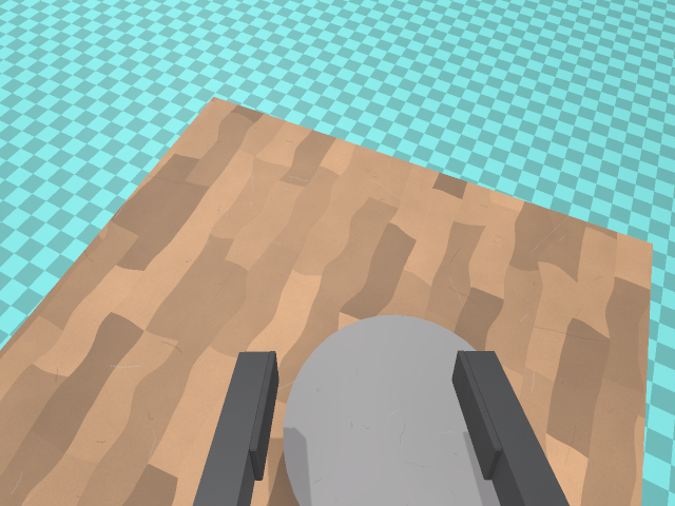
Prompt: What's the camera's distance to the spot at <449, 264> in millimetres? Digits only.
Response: 194

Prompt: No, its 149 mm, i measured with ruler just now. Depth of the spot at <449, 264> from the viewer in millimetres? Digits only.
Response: 149

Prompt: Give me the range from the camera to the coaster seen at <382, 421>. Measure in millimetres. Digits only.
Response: 120

